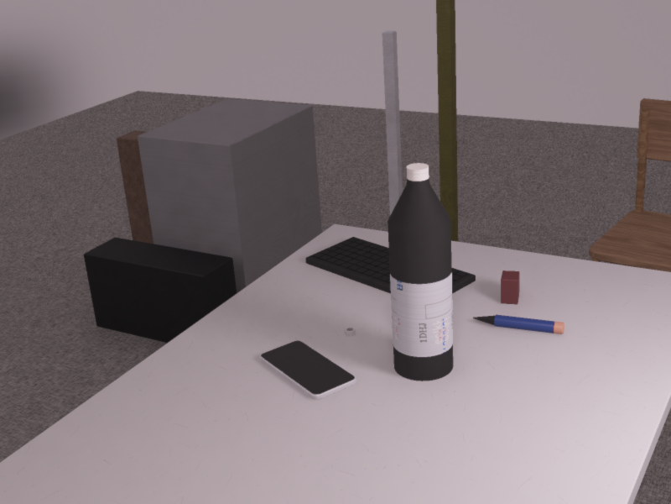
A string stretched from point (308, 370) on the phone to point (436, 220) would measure 31cm.
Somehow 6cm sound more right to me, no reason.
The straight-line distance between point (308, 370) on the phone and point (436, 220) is 31cm.
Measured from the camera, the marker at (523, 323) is 145cm away.
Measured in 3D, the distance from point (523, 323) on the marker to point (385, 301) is 25cm.
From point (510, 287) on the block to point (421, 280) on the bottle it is 31cm.
